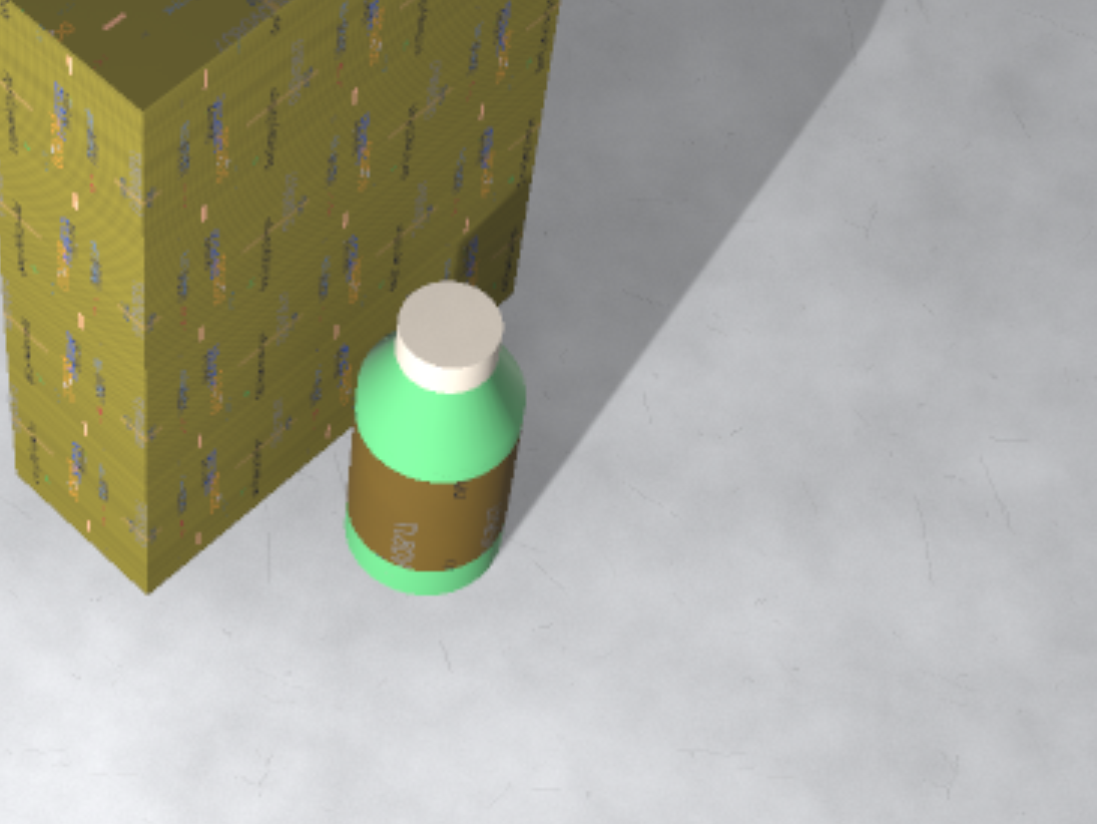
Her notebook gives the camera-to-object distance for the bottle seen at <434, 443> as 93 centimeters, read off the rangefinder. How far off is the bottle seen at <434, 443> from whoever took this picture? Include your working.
Depth ≈ 93.0 cm (your figure)
So the depth is 93.0 cm.
